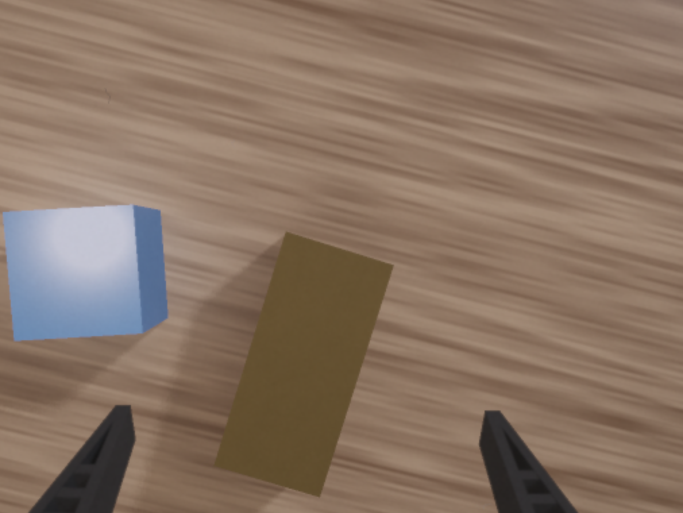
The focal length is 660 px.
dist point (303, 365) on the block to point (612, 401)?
I get 98 mm.
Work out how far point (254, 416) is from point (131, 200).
Straight line: 73 mm.
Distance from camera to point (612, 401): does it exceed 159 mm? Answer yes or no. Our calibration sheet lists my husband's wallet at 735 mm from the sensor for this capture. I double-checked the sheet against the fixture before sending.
yes
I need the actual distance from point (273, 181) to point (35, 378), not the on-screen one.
About 91 mm.
